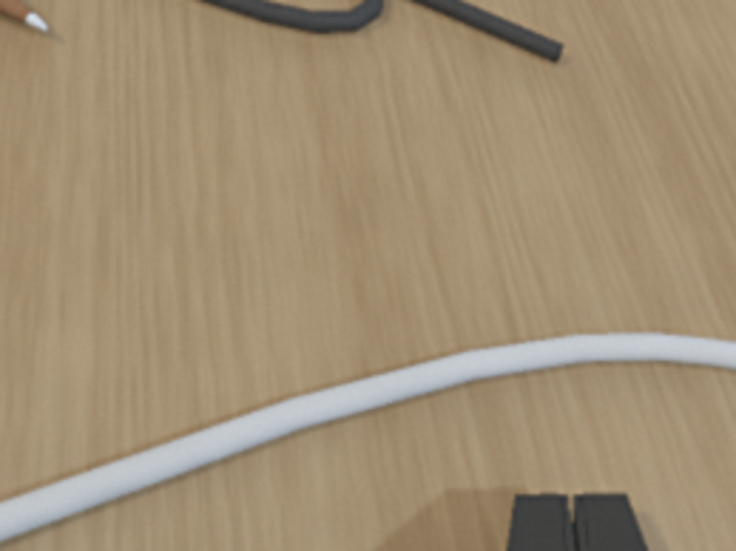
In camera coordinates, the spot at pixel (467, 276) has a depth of 180 millimetres.
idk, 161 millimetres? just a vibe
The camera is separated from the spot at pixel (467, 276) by 180 millimetres.
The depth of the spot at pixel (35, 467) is 149 millimetres.
